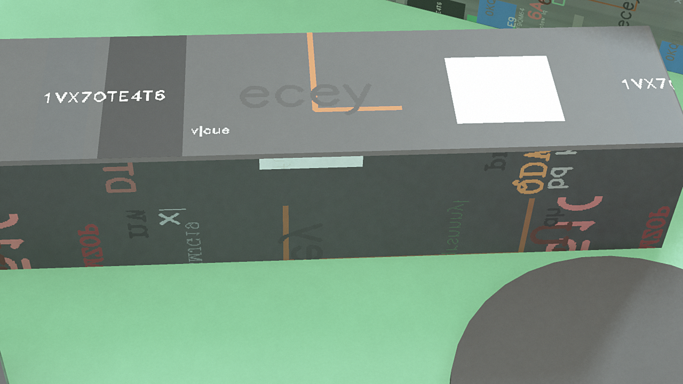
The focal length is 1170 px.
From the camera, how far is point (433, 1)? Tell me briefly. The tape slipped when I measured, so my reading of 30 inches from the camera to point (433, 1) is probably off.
Approximately 14.8 inches.
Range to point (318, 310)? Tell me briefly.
Point (318, 310) sits about 11.6 inches away.
